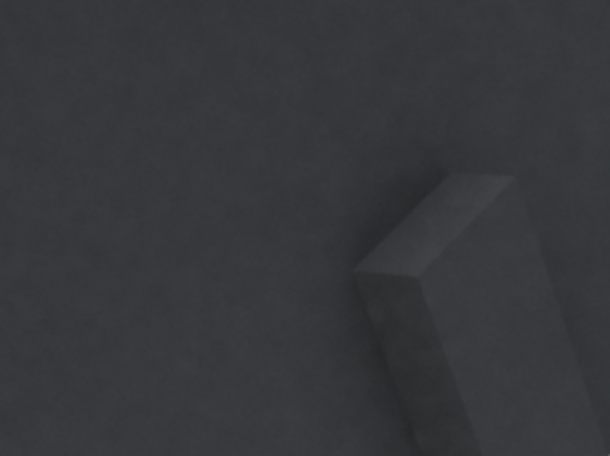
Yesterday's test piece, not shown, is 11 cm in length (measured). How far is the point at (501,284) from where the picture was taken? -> Approximately 70.9 cm
